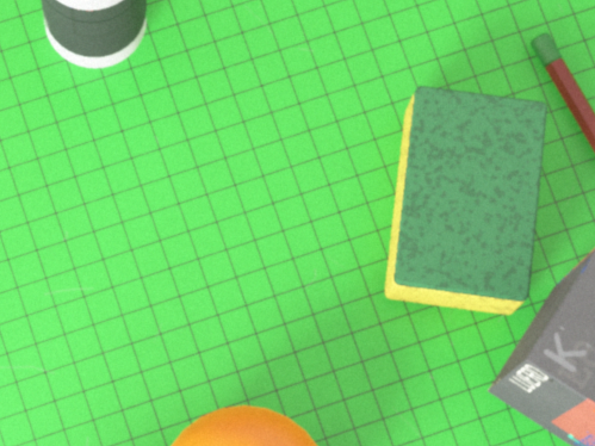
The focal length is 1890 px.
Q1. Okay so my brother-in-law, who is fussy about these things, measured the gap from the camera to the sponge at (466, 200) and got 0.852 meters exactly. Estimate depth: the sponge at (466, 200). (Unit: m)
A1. 0.852 meters

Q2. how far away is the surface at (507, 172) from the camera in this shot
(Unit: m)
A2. 0.856 meters

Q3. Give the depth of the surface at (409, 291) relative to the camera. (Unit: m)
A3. 0.855 meters

